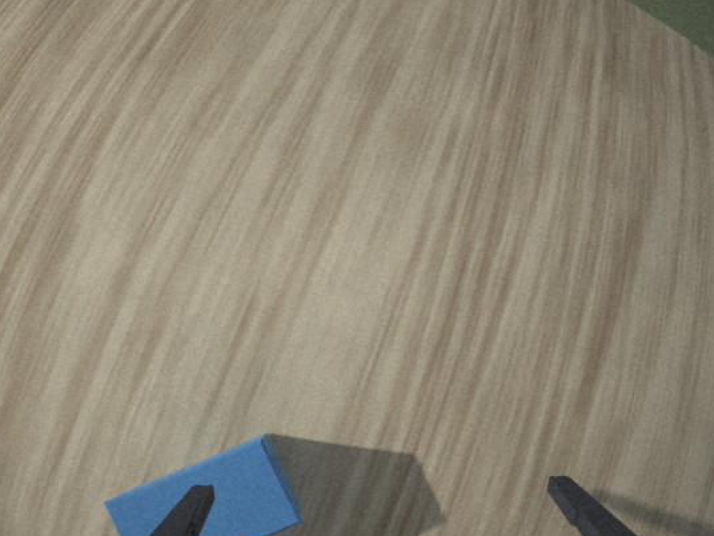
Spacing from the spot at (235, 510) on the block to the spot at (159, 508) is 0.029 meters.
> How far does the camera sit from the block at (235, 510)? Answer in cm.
16.1
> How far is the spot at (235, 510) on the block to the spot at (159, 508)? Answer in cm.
2.9
